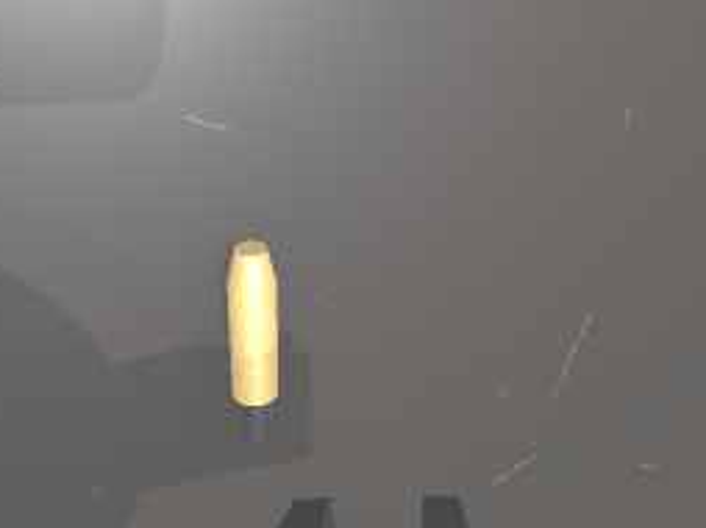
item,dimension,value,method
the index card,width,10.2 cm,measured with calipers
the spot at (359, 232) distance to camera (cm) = 16.6
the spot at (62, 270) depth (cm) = 15.3
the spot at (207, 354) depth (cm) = 17
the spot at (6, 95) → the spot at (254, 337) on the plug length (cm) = 5.6
